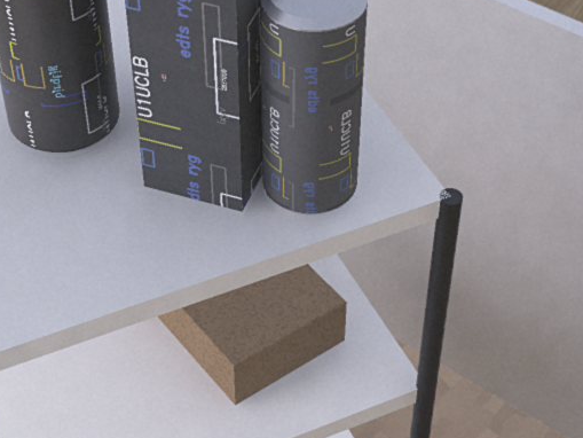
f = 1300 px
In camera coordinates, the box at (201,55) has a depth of 25.6 inches.
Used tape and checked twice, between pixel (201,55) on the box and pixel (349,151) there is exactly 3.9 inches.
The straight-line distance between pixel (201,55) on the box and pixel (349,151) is 3.9 inches.
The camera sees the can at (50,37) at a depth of 27.1 inches.
